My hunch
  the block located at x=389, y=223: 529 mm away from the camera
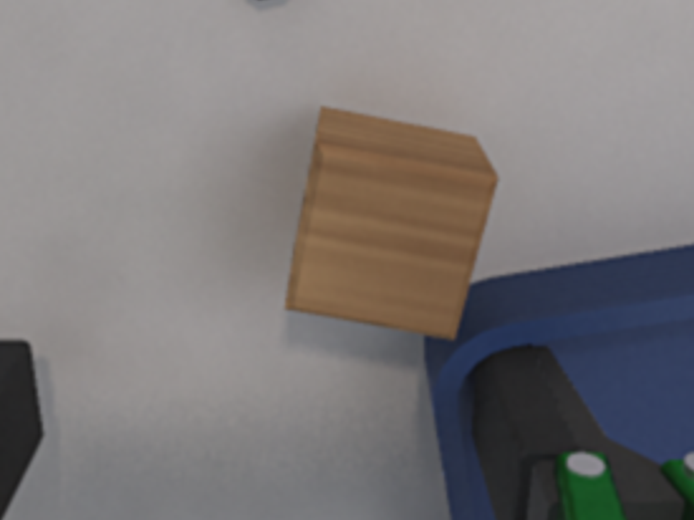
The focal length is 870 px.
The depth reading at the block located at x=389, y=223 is 121 mm.
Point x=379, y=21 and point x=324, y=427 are 75 mm apart.
